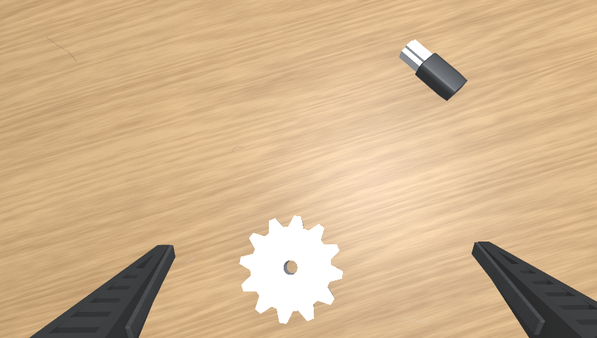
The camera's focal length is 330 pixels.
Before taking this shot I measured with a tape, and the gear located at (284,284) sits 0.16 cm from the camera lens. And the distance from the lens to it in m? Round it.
0.16 cm can't be right. It looks like about 0.16 m.
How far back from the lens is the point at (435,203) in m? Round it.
The camera is 0.18 m from the point at (435,203).
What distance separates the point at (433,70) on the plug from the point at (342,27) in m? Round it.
Roughly 0.07 m.
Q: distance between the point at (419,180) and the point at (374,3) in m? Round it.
0.12 m
